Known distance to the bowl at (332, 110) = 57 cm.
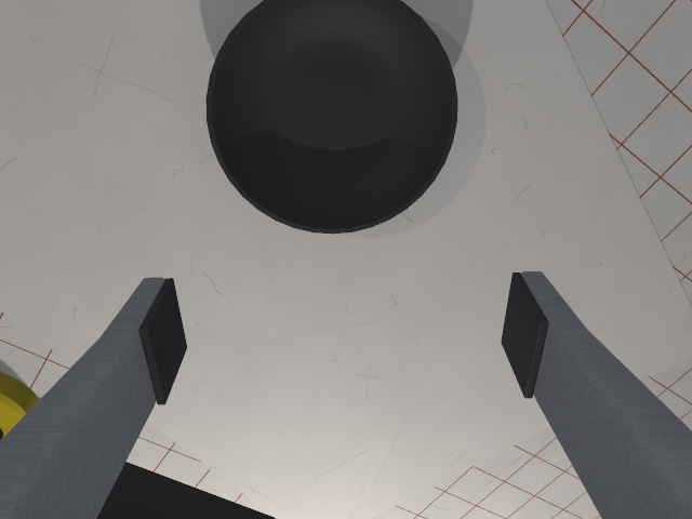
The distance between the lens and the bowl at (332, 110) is 57 cm.
